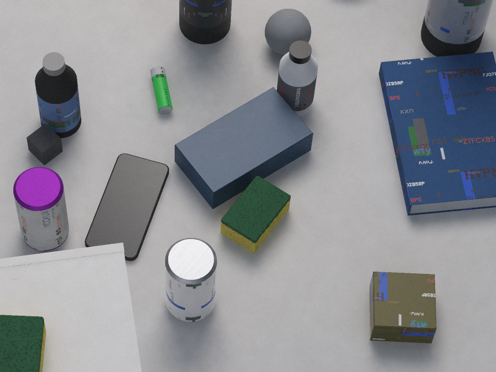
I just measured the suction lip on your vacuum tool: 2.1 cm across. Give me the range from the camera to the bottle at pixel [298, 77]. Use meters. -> 2.1 m
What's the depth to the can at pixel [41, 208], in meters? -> 1.98 m
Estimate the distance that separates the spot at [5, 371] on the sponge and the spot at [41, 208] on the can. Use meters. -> 0.56 m
